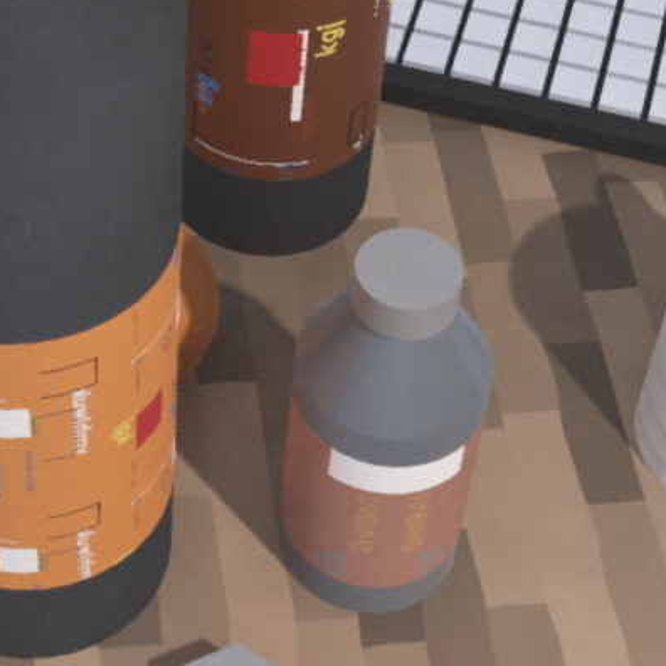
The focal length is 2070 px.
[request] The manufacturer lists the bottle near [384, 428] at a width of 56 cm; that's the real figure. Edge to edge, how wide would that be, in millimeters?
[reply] I think there's been a mix-up: it looks like 56 millimeters, not 56 cm.
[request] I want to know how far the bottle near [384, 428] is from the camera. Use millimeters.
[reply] Roughly 582 millimeters.
